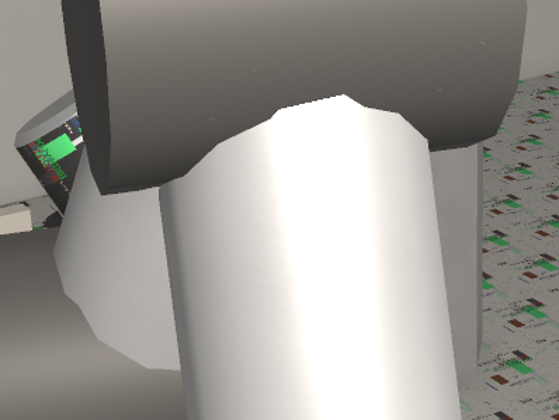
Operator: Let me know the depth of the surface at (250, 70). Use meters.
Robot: The camera is 0.324 m from the surface at (250, 70).
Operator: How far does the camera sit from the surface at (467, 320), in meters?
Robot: The camera is 2.346 m from the surface at (467, 320).
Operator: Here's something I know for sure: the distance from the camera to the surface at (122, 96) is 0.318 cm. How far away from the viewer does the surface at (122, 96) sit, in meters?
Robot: That 0.318 cm doesn't fit this picture. I'd estimate 0.318 m.
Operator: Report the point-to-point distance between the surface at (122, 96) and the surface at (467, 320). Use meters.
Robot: Estimated: 2.069 m.
